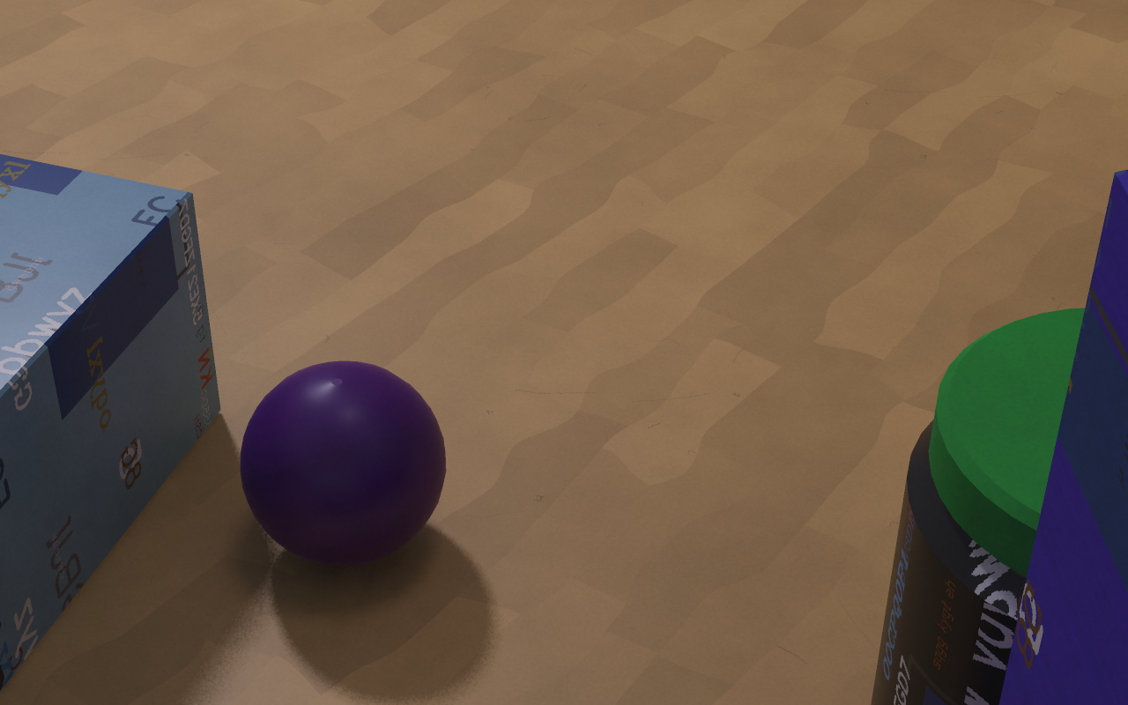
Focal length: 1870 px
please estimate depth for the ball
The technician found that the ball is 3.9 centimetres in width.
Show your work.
Physical size ≈ 3.9 cm, as given
Endpoints: (270, 390), (415, 535)
Size in pixels = √((415 - 270)² + (535 - 390)²) = 205 px
Depth = focal length · physical size / size in pixels = 1870 · 3.9 / 205 = 35.6 cm
